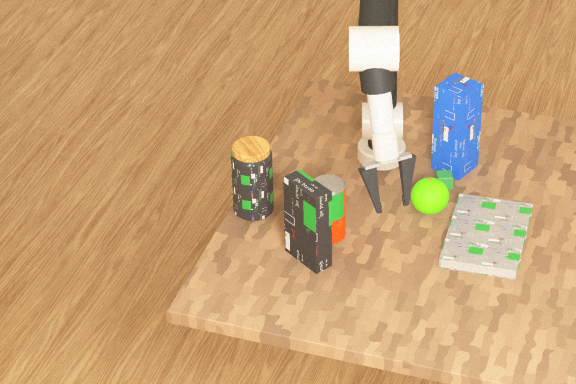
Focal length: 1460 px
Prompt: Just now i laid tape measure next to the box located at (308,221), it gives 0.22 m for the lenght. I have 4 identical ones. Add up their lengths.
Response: 0.88 m

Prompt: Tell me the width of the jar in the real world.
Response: 0.09 m

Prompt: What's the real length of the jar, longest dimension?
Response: 0.2 m

